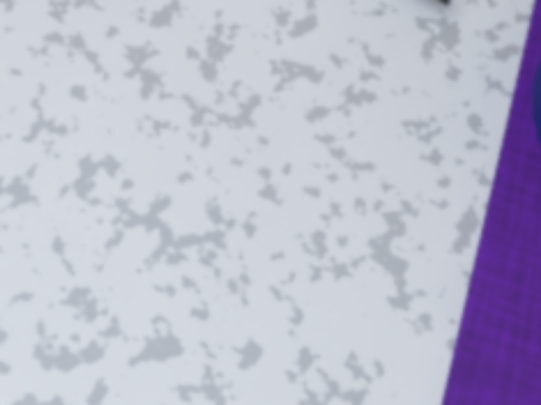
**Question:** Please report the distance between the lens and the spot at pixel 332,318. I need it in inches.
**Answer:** ~13.2 in

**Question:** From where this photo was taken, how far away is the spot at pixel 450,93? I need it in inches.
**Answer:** ~14.8 in

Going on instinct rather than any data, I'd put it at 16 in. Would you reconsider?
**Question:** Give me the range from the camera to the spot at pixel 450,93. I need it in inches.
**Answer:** ~14.8 in

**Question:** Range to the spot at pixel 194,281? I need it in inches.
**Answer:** ~13 in

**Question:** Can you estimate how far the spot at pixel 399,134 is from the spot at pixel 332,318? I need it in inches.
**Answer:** ~2.3 in

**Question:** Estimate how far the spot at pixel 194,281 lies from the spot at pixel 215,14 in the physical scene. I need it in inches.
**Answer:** ~3.2 in

